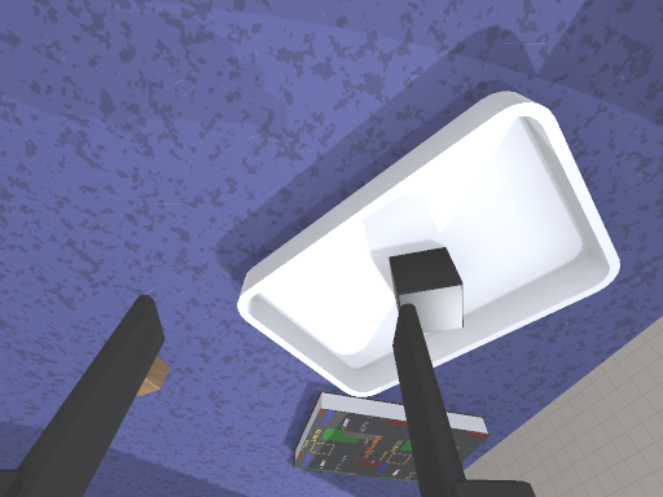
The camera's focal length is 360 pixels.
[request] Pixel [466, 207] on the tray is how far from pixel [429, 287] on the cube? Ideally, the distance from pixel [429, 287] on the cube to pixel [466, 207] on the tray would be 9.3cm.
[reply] About 7cm
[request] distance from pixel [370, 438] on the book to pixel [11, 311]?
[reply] About 40.1cm
